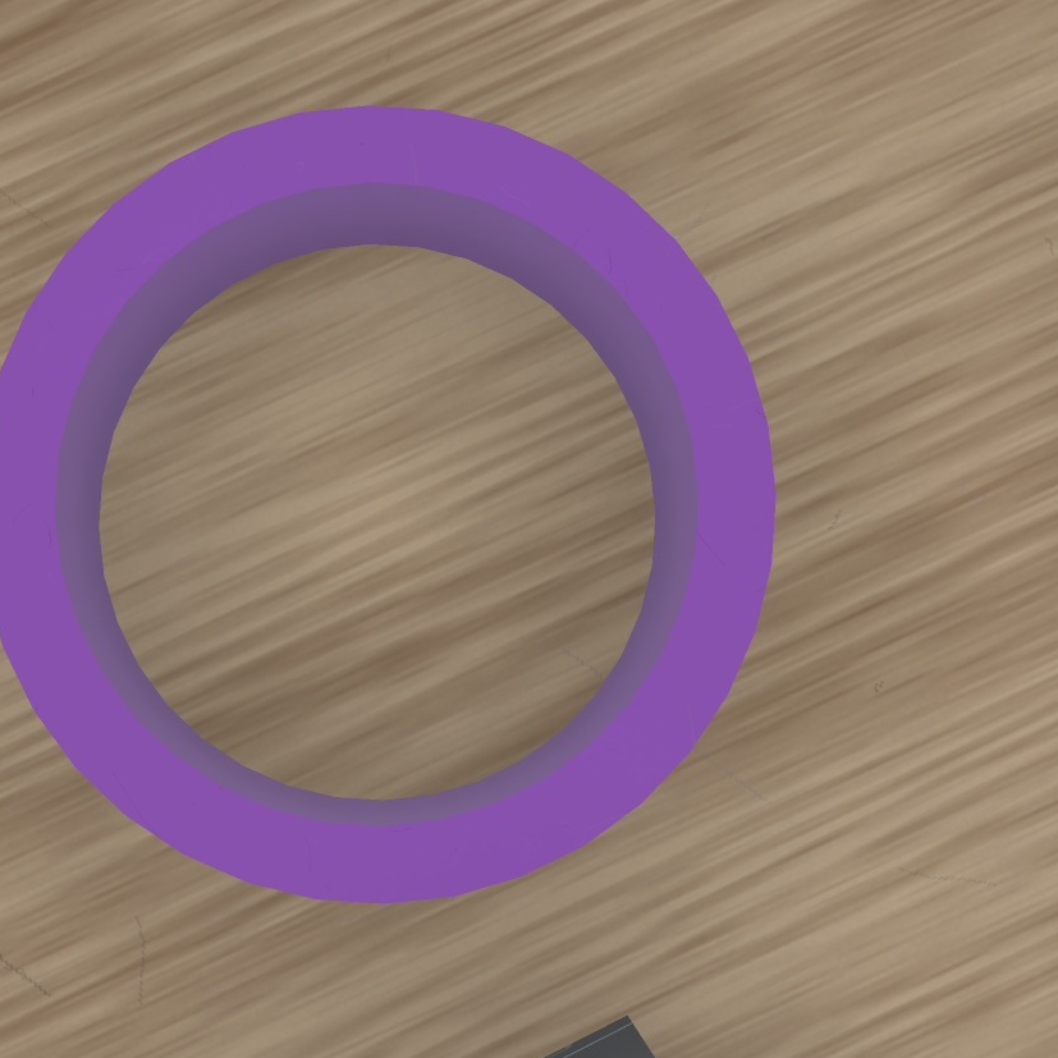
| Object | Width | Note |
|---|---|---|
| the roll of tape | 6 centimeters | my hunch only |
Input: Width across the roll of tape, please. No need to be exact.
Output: Probably around 9 centimeters.
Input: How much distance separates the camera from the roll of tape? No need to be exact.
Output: It's about 32 centimeters away.
